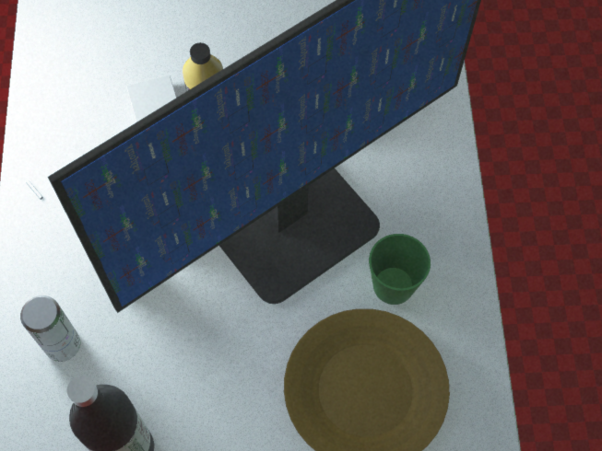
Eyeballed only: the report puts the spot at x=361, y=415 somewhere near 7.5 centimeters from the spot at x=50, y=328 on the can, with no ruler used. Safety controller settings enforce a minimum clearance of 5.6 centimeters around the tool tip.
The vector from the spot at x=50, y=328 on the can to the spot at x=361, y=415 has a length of 44 centimeters.
